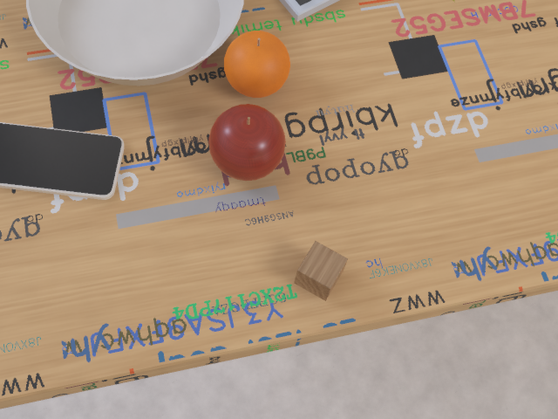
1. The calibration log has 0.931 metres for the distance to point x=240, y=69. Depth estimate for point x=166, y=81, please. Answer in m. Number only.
0.991
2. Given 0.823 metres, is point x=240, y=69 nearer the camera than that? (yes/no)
No
